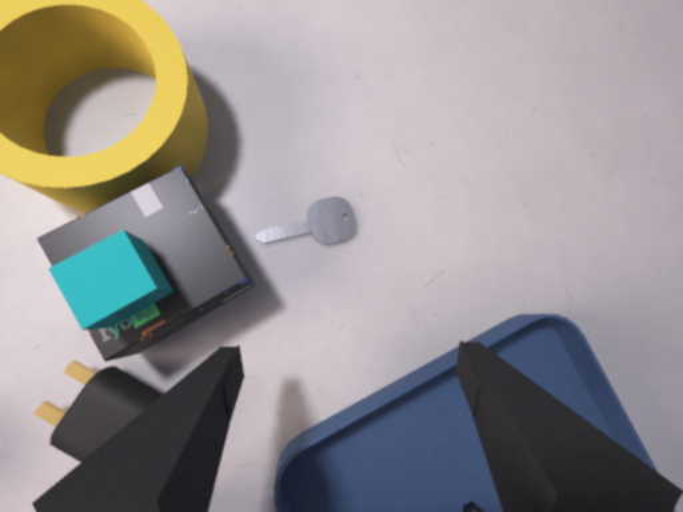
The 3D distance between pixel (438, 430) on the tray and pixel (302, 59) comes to 9.4 inches.
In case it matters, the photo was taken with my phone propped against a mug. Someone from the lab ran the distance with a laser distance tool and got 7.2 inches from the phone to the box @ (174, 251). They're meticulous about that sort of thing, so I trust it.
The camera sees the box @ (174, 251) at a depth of 7.2 inches.
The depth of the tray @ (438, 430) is 8.8 inches.
